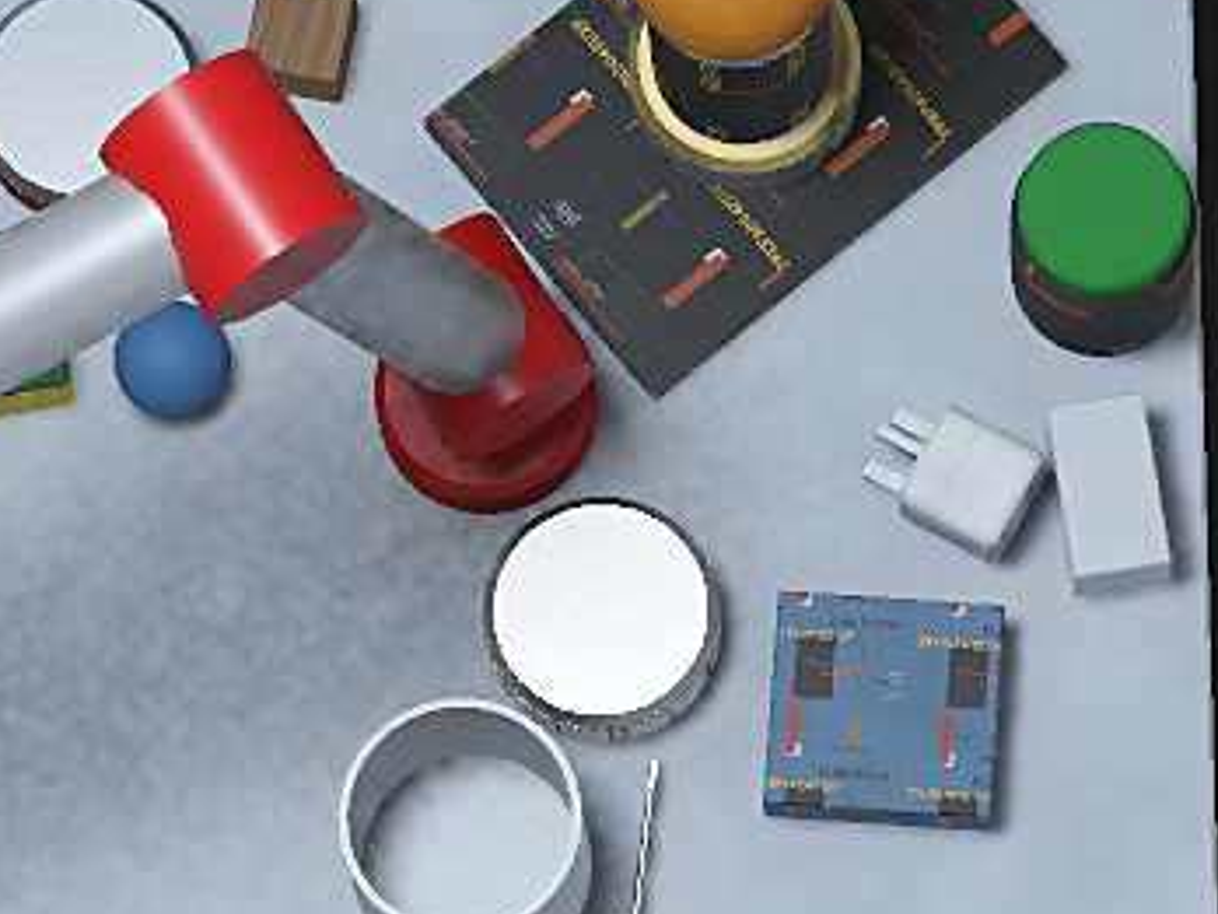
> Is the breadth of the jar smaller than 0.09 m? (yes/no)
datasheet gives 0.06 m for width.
Yes
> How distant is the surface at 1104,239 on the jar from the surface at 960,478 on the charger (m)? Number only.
0.1
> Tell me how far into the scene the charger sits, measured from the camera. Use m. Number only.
3.91
